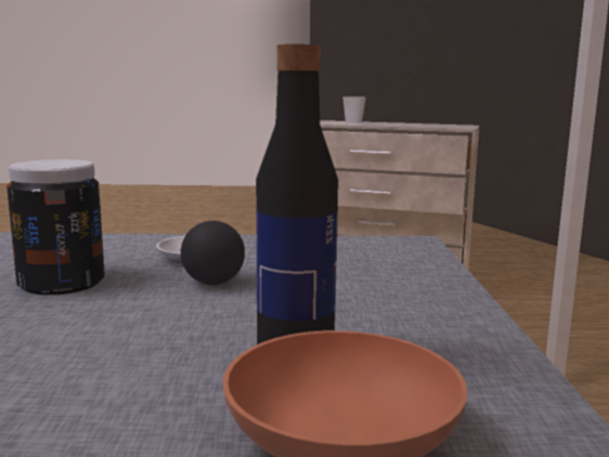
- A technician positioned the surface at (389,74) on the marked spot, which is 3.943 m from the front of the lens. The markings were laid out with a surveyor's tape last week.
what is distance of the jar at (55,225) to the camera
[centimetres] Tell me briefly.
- 51.9 centimeters.
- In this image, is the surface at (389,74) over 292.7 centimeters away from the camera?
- yes
